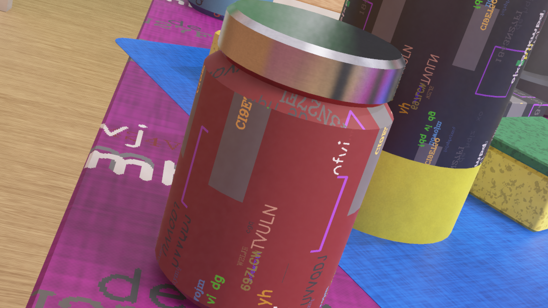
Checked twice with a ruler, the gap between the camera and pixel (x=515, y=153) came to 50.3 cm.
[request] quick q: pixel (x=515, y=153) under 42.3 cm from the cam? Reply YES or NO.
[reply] NO
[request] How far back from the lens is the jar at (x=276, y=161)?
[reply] 26.2 cm
